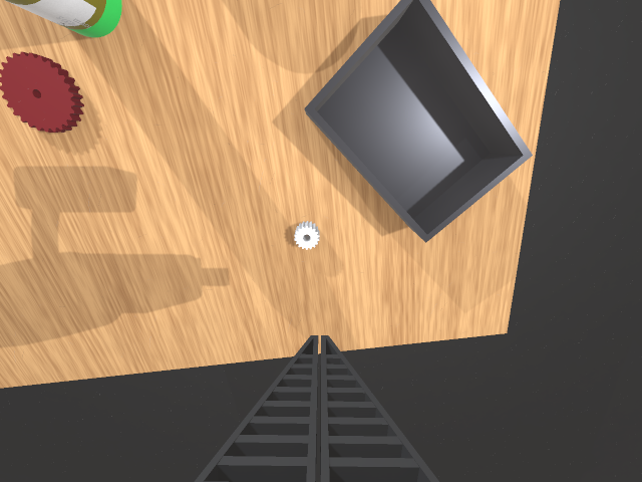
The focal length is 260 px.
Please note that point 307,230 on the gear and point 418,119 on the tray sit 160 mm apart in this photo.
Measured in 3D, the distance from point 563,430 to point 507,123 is 3162 mm.
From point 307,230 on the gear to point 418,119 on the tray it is 160 mm.
